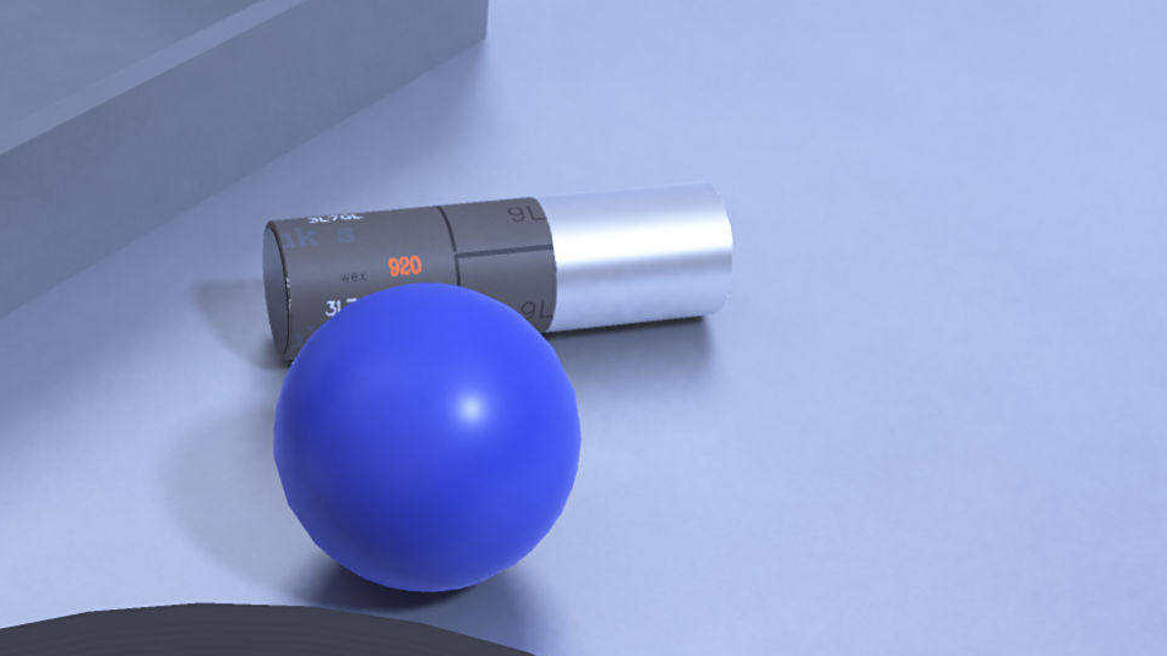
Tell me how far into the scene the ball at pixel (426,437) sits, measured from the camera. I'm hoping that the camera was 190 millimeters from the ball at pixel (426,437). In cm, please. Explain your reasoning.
Real size ≈ 3.8 cm
Endpoints: (289, 505), (562, 368)
Apparent size = √((562 - 289)² + (505 - 368)²) = 305 px
Focal length ≈ 2070 px
Distance from the camera = focal length × real size / apparent size = 2070 × 3.8 / 305 = 25.8 cm
